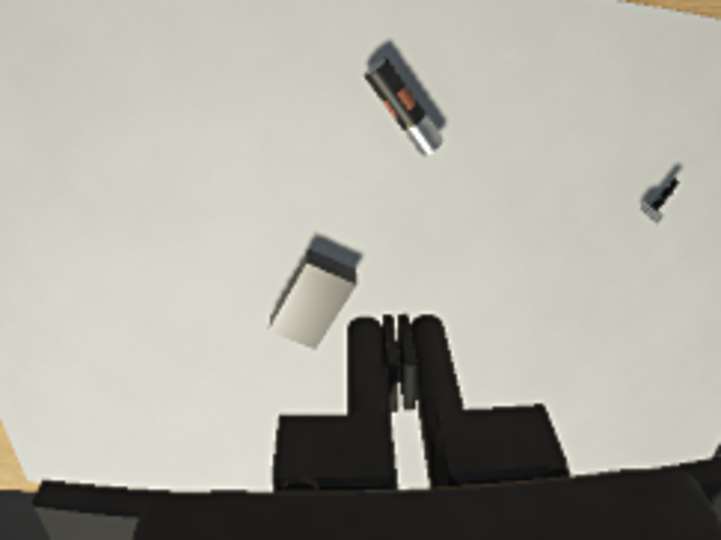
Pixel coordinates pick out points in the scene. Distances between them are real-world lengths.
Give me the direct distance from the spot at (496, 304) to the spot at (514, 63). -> 14.4 centimetres
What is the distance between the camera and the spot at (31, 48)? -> 27.8 centimetres
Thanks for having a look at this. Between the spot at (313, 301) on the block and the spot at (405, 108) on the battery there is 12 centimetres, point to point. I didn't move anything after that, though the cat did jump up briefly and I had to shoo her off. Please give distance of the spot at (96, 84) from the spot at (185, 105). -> 4.9 centimetres
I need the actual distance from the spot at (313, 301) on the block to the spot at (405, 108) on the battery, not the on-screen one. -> 12 centimetres
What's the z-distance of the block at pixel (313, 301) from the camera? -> 34.9 centimetres
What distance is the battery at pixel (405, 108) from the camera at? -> 29.2 centimetres
